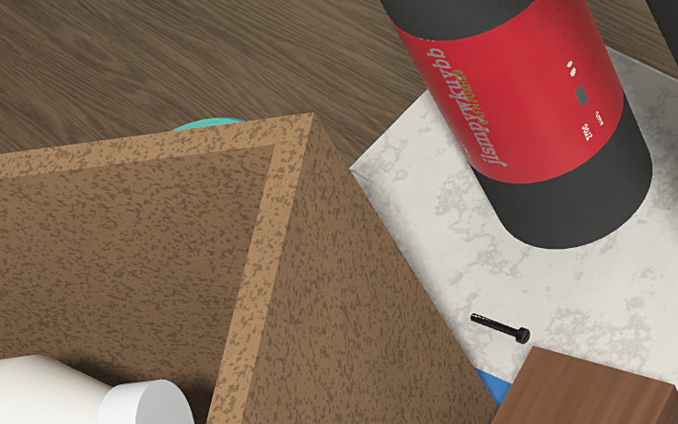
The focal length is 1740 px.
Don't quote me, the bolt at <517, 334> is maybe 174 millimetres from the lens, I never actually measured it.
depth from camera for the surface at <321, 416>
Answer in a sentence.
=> I'd estimate 458 millimetres.
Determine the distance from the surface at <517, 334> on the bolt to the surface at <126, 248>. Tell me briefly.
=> About 156 millimetres.
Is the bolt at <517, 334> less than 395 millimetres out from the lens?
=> No.
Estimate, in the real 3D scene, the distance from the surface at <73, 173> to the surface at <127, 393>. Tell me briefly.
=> Estimated: 67 millimetres.
